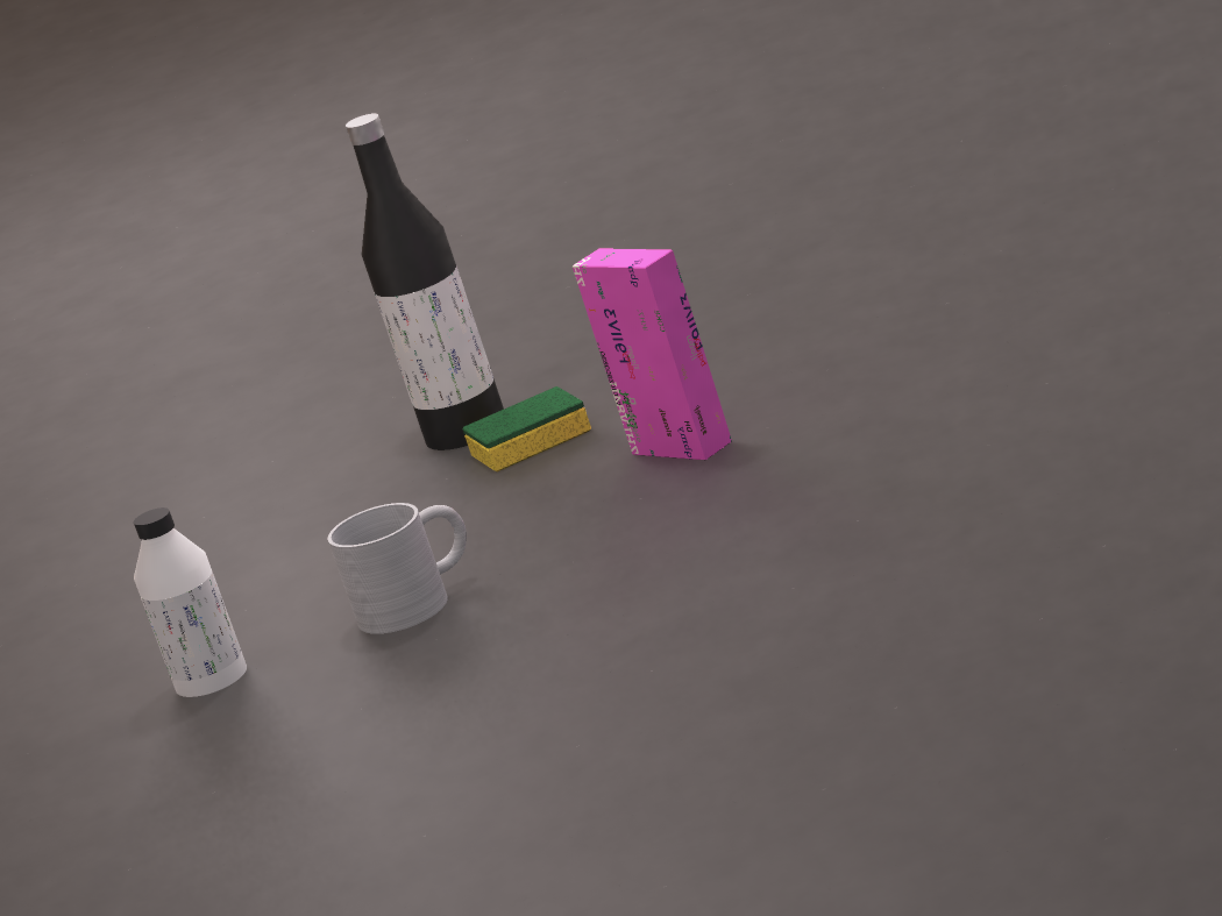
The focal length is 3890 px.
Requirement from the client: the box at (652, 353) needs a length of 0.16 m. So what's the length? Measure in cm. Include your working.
Distance ≈ 322.0 cm
Opposite edges: (619, 250), (684, 457)
Size in pixels = √((684 - 619)² + (457 - 250)²) = 217 px
Actual size = distance · size in pixels / focal length = 322.0 · 217 / 3890 = 18.0 cm
